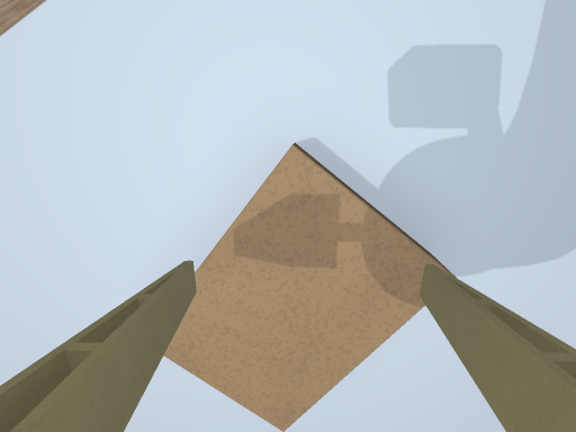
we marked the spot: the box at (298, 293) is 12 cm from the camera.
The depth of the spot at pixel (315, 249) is 11.4 cm.
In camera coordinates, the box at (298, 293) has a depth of 12 cm.
